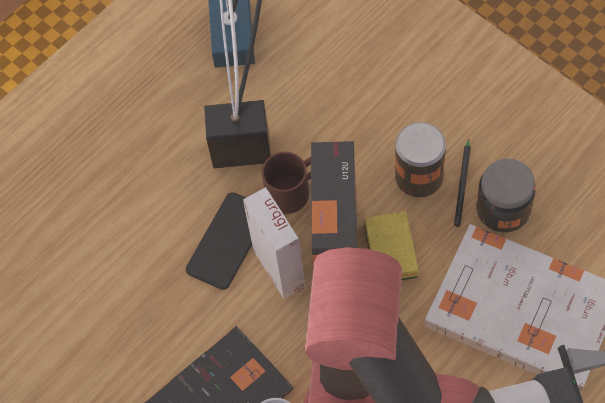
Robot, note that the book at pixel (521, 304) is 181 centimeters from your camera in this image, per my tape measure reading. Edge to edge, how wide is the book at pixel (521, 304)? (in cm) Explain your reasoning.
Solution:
Distance = 181.0 cm, as given
Edges: (501, 359), (544, 254)
Size in the image = sqrt((544 - 501)**2 + (359 - 254)**2) = 113 px
Focal length ~ 1390 px
Real size = distance * size in the image / focal length = 181.0 * 113 / 1390 = 14.7 cm
